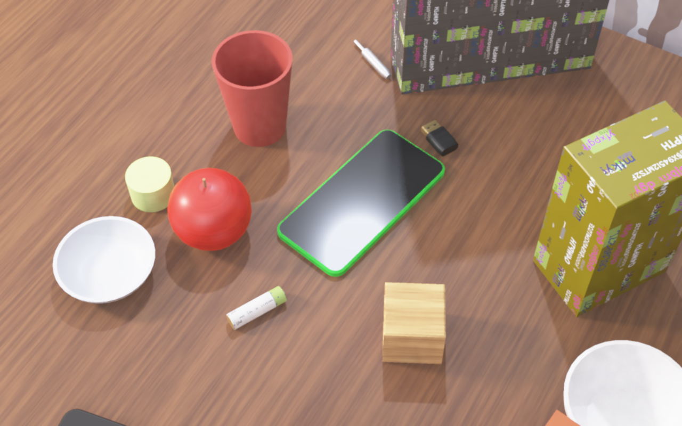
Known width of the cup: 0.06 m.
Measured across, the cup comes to 0.06 m.
